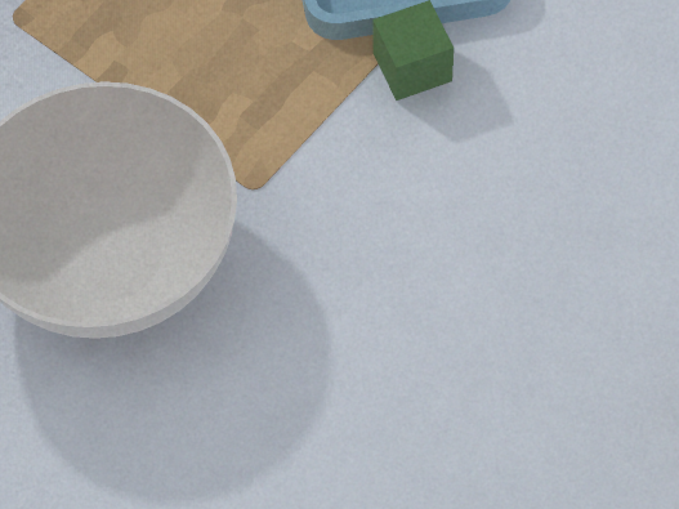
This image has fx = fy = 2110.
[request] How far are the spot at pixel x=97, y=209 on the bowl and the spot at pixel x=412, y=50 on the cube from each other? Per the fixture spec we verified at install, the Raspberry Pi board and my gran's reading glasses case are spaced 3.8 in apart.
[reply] ~8.4 in
